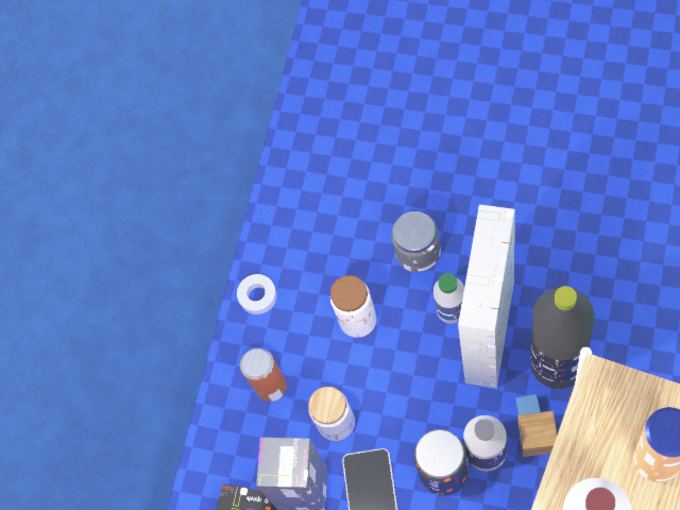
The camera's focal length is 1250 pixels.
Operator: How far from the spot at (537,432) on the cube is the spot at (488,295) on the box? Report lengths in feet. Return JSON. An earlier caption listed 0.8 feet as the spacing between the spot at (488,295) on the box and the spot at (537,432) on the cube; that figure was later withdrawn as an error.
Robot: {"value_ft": 0.9}
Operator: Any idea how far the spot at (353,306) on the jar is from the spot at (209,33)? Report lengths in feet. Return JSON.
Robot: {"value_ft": 5.1}
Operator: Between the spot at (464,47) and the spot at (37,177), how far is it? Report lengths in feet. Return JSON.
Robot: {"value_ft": 4.6}
